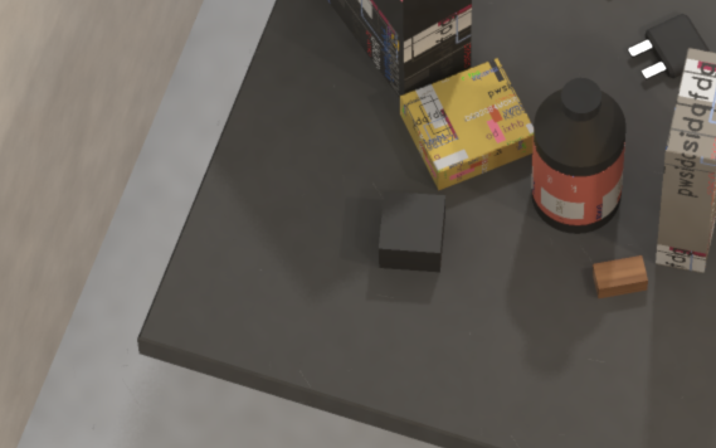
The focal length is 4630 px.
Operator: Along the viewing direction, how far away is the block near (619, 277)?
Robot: 11.5 ft
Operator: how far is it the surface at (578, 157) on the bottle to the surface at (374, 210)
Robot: 0.6 ft
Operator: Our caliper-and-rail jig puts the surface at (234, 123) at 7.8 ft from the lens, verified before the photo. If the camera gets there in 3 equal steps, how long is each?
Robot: 2.6 ft
